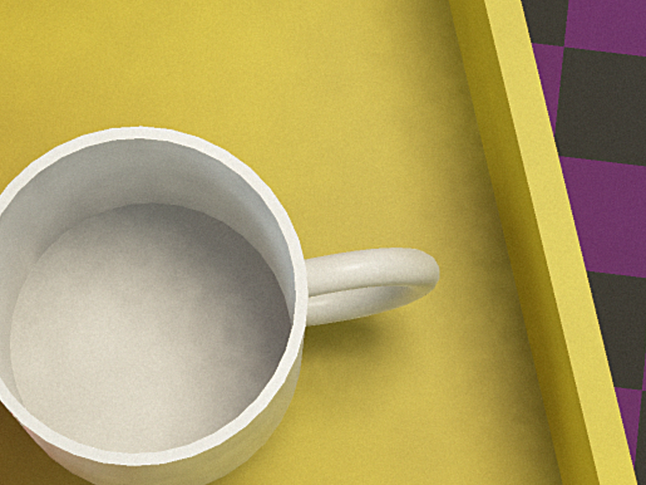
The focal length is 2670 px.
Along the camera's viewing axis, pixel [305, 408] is 75.5 cm out.
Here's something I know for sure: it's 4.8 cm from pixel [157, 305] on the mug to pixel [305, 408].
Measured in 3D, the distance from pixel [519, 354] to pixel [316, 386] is 5.5 cm.
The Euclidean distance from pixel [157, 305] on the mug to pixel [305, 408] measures 4.8 cm.
